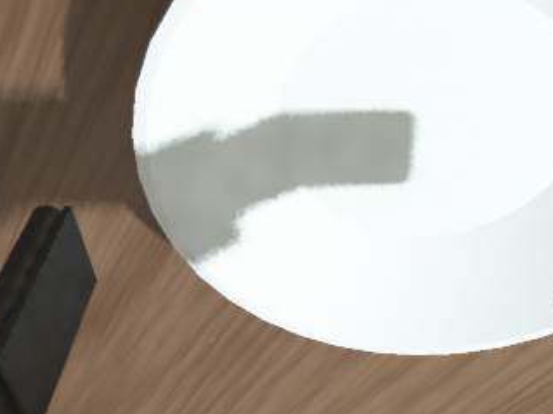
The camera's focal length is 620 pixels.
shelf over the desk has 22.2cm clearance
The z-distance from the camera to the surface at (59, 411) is 27.5cm.
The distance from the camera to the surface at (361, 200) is 17.4cm.
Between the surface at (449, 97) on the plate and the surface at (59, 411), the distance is 21.4cm.
